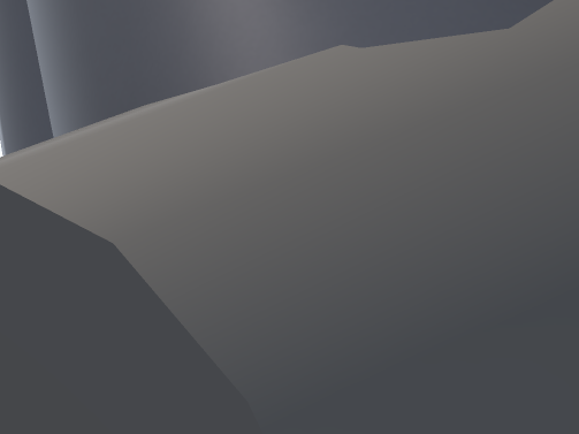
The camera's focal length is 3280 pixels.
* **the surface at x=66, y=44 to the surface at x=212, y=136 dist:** 0.057 m
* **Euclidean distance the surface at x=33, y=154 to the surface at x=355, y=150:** 0.035 m
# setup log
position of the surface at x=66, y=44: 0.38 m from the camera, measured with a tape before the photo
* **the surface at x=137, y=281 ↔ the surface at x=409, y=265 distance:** 0.028 m
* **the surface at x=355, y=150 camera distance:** 0.327 m
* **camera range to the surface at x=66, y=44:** 0.38 m
